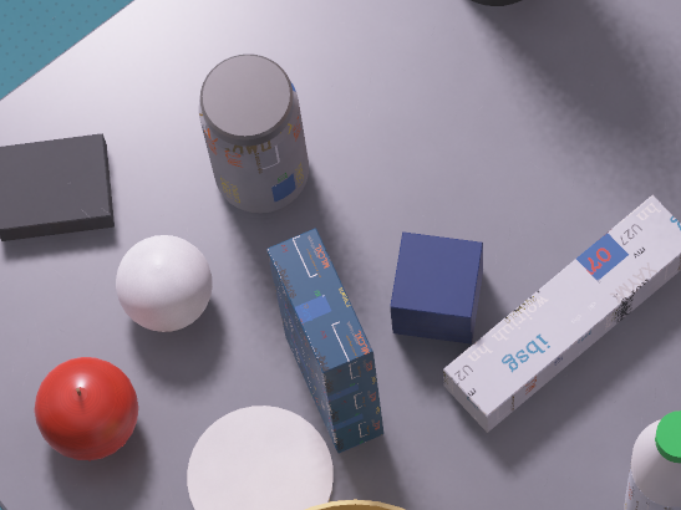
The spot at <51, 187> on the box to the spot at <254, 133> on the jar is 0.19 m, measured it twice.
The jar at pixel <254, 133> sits 1.89 m from the camera.
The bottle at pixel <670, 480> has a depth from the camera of 1.78 m.
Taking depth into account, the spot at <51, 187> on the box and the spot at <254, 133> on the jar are 0.19 m apart.
